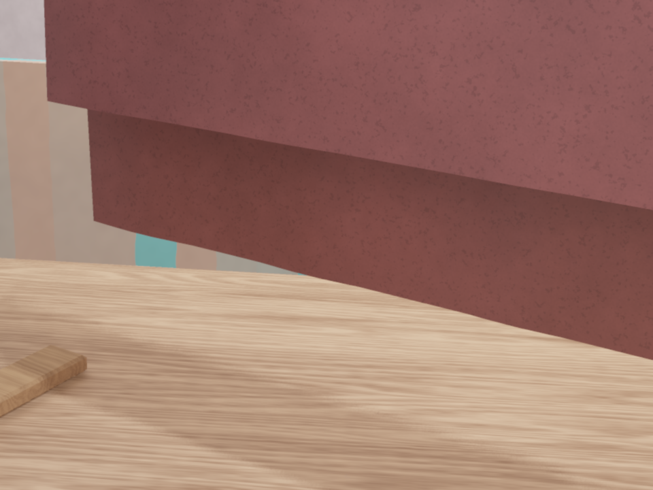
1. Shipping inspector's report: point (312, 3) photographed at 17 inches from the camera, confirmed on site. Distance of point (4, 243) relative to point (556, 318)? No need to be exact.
roughly 38 inches
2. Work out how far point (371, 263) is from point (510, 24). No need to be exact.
roughly 6 inches
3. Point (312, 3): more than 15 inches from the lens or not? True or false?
true
